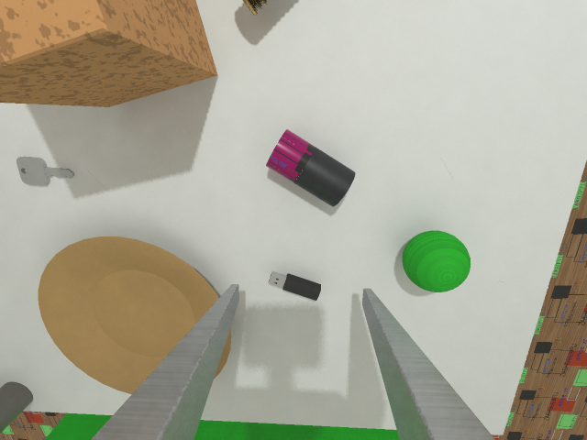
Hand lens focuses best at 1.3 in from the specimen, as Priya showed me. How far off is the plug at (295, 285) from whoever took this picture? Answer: approximately 8.3 in
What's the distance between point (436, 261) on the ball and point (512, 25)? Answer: approximately 5.4 in
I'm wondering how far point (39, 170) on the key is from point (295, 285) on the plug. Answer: approximately 8 in
